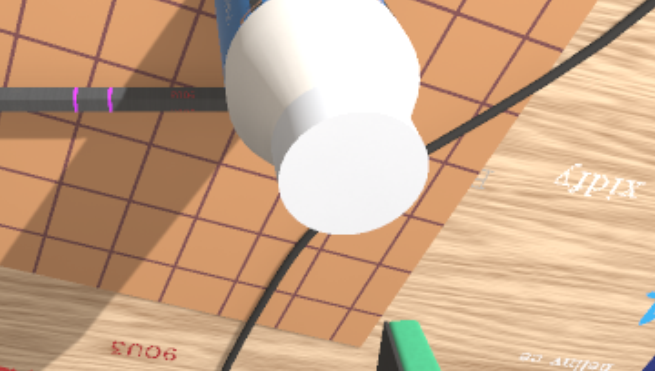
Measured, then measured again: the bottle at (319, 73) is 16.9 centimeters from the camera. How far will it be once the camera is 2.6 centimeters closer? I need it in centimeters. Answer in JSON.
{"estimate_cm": 14.3}
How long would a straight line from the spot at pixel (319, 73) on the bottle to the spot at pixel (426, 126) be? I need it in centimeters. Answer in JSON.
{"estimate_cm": 15.6}
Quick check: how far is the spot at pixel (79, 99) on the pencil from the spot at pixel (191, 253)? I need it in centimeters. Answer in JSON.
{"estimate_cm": 10.3}
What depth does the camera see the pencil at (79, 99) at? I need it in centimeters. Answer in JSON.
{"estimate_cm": 26.8}
